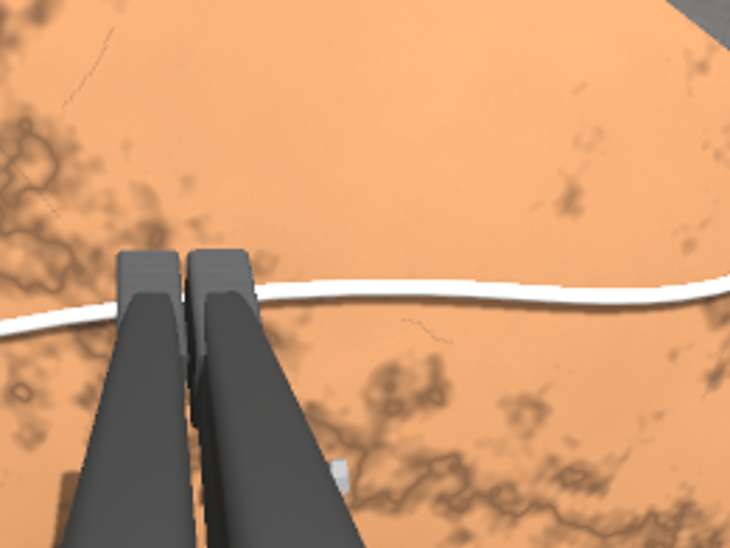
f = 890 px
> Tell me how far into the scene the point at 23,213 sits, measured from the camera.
8.5 inches or so.
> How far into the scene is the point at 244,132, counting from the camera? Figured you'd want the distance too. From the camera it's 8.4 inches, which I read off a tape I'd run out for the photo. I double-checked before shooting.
You said it's 8.4 inches.
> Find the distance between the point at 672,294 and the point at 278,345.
Straight line: 4.2 inches.
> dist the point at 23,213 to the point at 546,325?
I get 5.6 inches.
